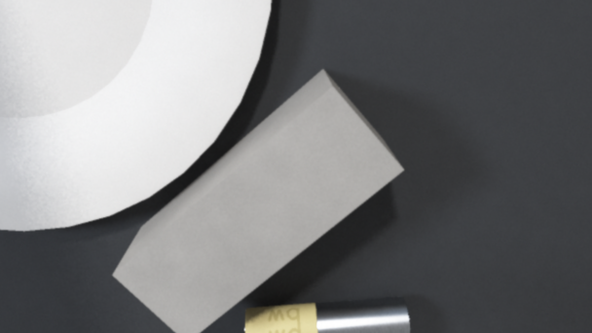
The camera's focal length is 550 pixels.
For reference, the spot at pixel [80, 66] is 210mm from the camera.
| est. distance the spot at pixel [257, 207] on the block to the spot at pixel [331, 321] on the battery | 72mm |
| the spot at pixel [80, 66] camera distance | 210mm |
